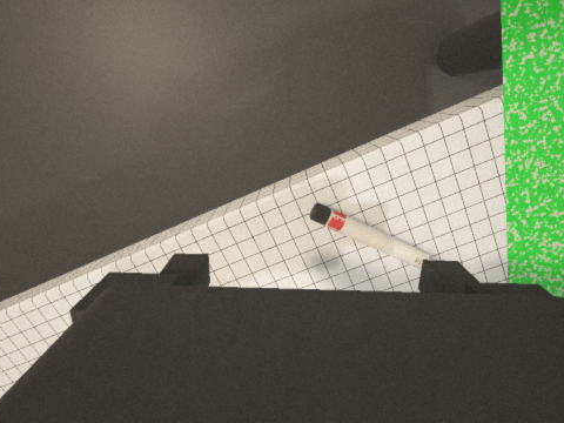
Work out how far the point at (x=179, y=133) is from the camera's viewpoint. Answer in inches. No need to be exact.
30in
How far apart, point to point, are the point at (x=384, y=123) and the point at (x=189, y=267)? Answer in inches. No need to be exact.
28in
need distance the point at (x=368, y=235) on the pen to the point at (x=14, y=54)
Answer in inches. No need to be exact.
36in
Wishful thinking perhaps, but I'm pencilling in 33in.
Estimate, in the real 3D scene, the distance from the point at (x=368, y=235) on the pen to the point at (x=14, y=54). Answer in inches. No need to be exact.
36in
